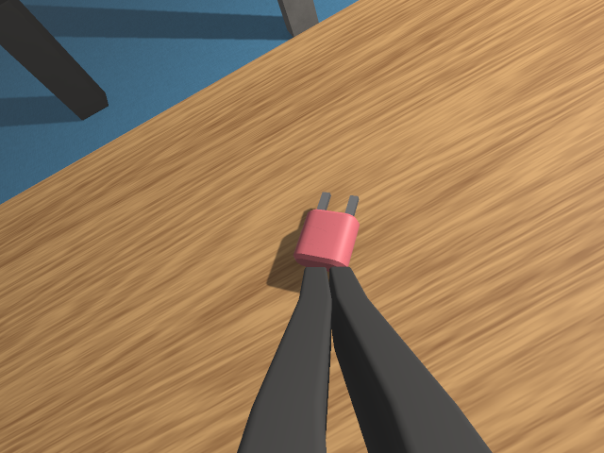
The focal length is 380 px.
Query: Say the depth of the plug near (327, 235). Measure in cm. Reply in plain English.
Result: Estimated at 26 centimeters.
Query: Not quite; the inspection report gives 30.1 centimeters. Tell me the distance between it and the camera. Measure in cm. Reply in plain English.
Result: It's 30.1 centimeters, as stated.
